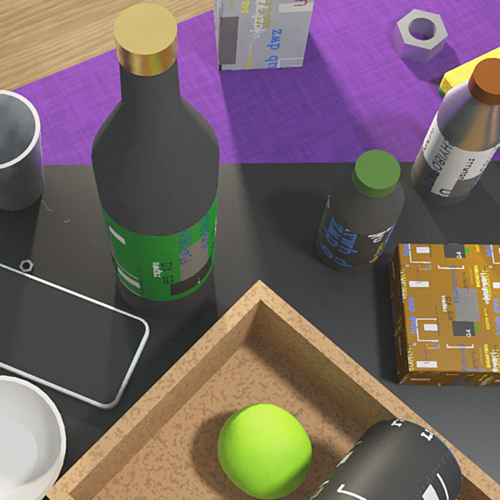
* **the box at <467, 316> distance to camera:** 24.9 inches
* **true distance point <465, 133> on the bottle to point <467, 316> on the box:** 5.1 inches
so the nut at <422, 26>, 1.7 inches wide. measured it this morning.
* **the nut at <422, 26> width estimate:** 1.7 inches
